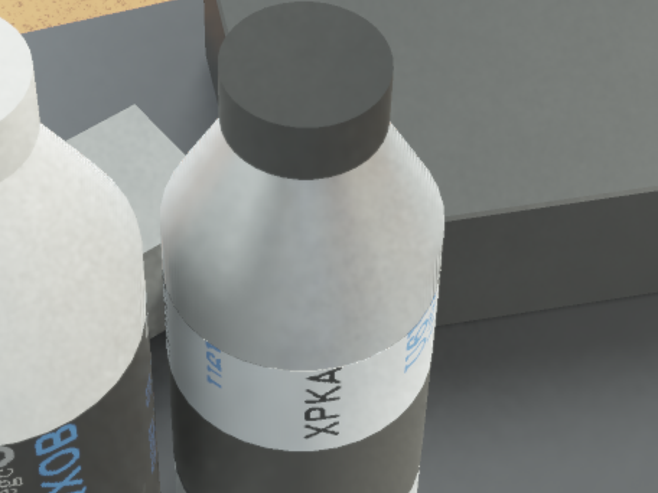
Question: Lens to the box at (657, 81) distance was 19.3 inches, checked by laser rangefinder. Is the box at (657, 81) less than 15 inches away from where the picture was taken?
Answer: no

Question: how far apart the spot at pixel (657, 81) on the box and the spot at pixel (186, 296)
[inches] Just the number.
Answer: 6

